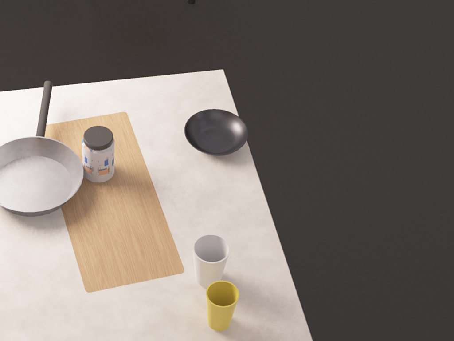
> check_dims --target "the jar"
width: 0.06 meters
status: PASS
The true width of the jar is 0.06 meters.
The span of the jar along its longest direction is 0.11 meters.
